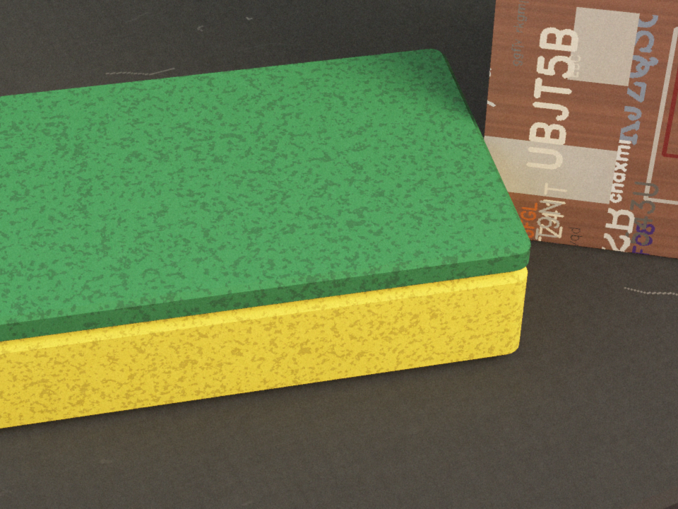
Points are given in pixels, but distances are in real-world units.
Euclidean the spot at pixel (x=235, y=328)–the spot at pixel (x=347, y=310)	2.1 centimetres.
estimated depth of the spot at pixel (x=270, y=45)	37.3 centimetres.
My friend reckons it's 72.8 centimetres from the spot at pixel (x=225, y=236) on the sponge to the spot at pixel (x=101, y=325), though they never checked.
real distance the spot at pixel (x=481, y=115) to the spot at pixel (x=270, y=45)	5.9 centimetres.
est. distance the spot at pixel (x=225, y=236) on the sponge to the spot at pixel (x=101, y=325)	2.9 centimetres.
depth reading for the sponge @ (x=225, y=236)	27.4 centimetres.
